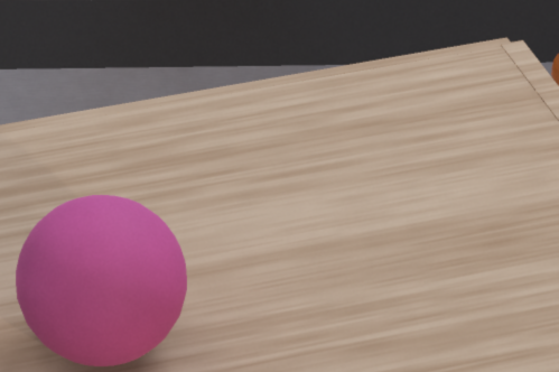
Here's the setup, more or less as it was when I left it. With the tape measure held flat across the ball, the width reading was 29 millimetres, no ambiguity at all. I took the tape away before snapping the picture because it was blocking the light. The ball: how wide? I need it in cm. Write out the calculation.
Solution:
True size = 2.9 cm (as stated)
No estimate is needed, so the answer is 2.9 cm.
